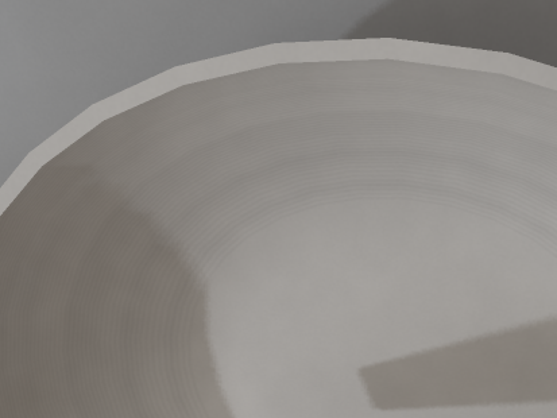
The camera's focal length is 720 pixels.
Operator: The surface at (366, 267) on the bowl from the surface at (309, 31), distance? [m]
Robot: Measured point to point, the surface at (366, 267) on the bowl and the surface at (309, 31) are 0.052m apart.
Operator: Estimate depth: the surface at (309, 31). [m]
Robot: Along the camera's viewing axis, the surface at (309, 31) is 0.139m out.
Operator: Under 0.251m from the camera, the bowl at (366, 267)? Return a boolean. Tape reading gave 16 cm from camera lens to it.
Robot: True
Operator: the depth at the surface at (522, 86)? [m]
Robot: Along the camera's viewing axis, the surface at (522, 86) is 0.102m out.
